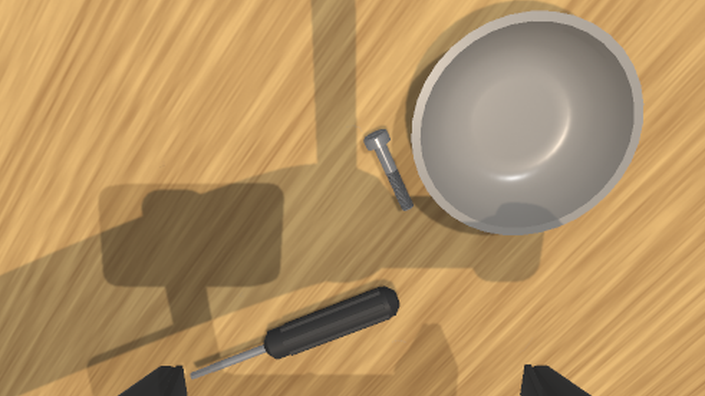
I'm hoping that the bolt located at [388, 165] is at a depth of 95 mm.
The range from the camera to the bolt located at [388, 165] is 205 mm.
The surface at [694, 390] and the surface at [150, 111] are 264 mm apart.
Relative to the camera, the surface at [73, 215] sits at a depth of 221 mm.
